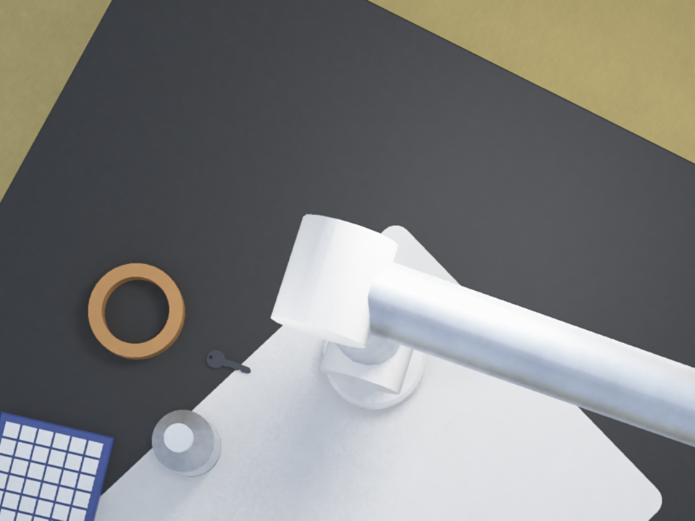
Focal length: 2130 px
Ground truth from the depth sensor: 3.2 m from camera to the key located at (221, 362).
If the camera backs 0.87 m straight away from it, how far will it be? 4.07 m
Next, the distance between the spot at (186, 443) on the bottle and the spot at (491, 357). 0.66 m
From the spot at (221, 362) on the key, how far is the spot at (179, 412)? 0.18 m
